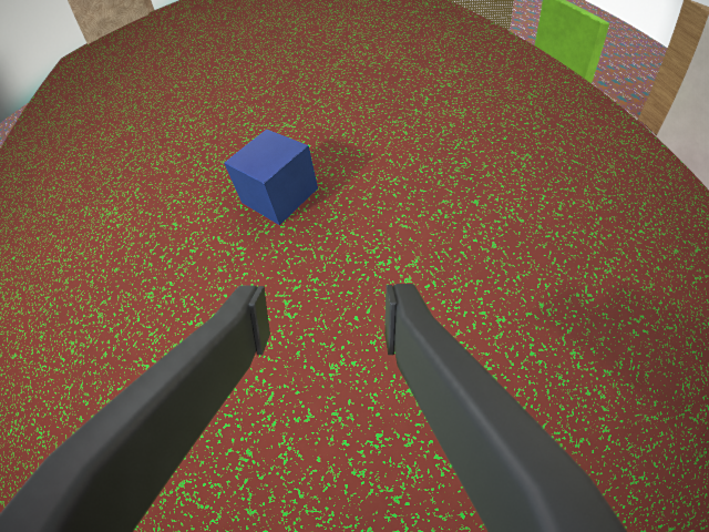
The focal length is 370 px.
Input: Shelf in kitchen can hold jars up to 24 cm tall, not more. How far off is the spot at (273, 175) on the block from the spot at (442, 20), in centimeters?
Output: Roughly 57 cm.
